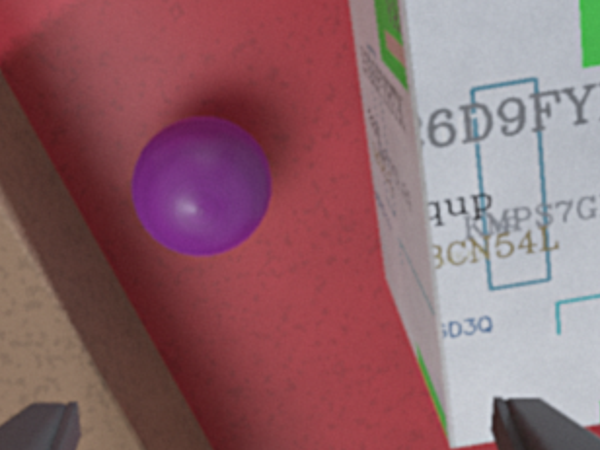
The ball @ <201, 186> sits 198 millimetres from the camera.
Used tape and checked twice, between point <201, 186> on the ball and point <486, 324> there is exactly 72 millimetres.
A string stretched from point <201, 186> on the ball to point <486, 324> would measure 72 millimetres.
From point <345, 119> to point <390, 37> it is 71 millimetres.
